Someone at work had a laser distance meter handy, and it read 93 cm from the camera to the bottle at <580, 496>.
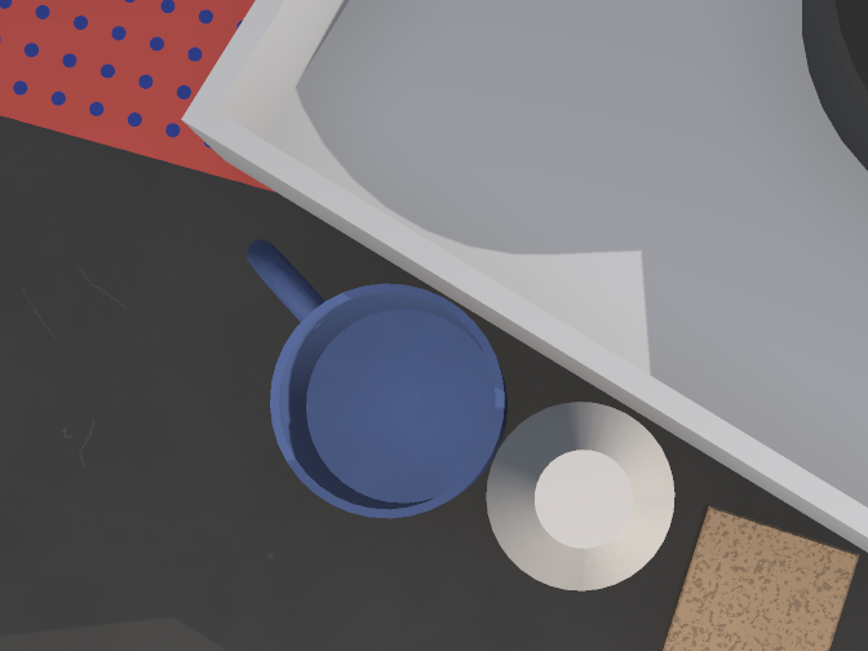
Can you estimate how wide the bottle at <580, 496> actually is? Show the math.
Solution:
Distance from the camera = 93.0 cm (given)
Edge pixels: (514, 429), (646, 562)
Apparent span = sqrt((646 - 514)^2 + (562 - 429)^2) = 187 px
Focal length: about 2560 px
True span = distance from the camera * apparent span / focal length = 93.0 * 187 / 2560 = 6.8 cm
